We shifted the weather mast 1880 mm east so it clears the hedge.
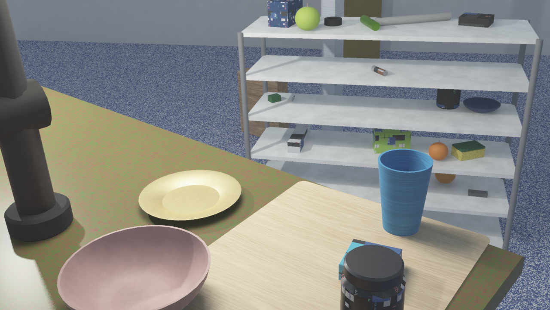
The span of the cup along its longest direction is 120 mm.
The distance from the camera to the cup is 742 mm.
